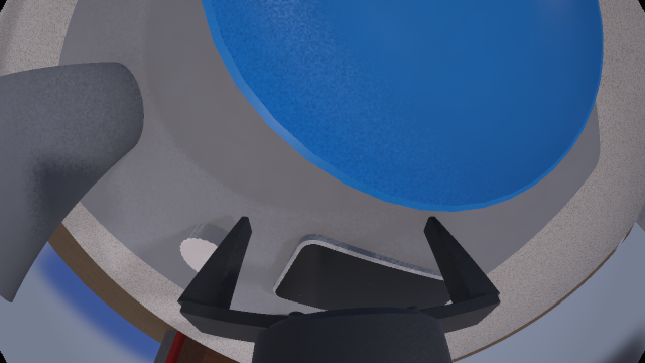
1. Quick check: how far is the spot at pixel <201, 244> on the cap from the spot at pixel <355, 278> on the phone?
10 centimetres
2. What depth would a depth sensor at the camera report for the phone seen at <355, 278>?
14 centimetres
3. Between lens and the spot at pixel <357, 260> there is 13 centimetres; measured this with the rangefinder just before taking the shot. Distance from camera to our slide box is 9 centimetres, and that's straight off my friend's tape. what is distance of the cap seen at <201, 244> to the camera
12 centimetres
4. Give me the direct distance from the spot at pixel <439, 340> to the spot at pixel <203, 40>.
14 centimetres
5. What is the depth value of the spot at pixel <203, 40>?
8 centimetres
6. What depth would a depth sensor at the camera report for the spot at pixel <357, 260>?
13 centimetres
